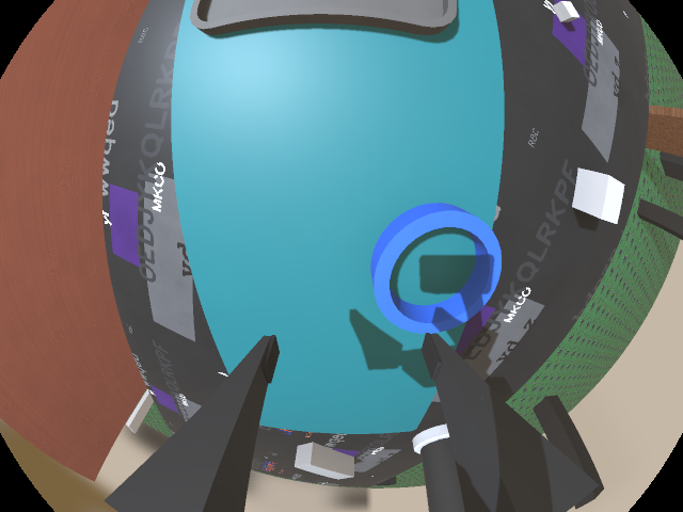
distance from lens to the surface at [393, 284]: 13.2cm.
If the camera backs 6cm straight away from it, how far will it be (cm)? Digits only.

19.2

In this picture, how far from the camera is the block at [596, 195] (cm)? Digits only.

8.4

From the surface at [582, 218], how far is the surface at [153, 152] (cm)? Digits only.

29.1

